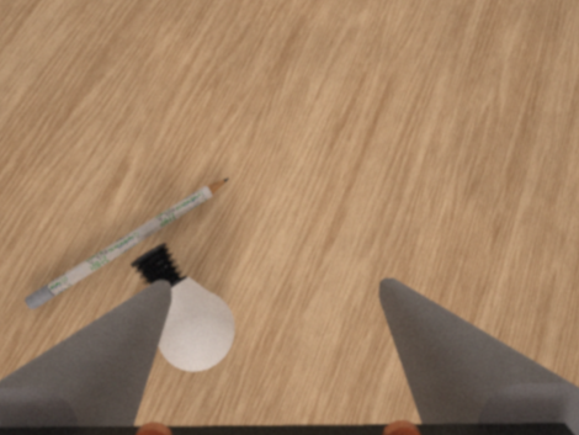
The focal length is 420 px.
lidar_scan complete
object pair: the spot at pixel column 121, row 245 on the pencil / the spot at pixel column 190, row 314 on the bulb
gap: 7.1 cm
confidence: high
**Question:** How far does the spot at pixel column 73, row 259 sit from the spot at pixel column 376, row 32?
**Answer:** 30.4 cm

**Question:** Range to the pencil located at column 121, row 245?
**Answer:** 27 cm

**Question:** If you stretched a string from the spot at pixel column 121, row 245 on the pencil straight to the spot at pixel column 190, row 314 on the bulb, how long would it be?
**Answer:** 7.1 cm

